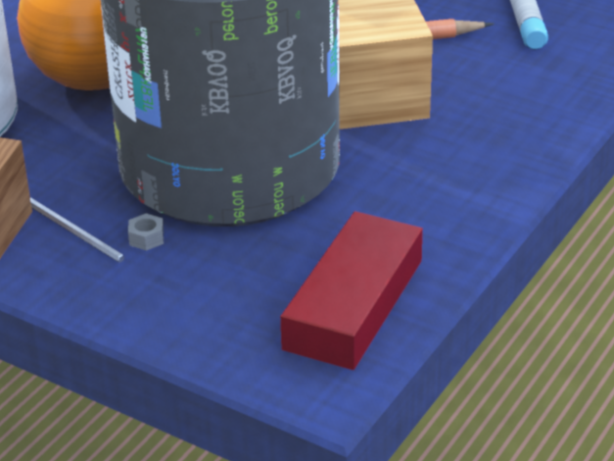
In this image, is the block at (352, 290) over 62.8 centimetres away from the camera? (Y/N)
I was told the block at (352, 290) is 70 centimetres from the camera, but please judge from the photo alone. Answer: N
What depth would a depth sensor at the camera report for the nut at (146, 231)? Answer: The distance from the camera to the nut at (146, 231) is 59 centimetres.
